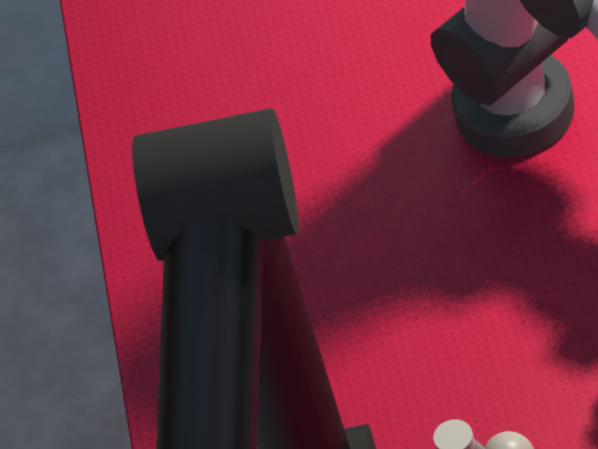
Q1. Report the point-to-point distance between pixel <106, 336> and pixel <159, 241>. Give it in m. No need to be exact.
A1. The distance from pixel <106, 336> to pixel <159, 241> is 1.6 meters.

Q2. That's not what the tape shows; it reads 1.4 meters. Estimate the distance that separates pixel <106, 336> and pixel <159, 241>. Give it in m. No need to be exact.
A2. Taking depth into account, pixel <106, 336> and pixel <159, 241> are 1.4 meters apart.

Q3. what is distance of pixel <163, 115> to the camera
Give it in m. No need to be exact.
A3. Measured from the camera, pixel <163, 115> is 2.1 meters away.

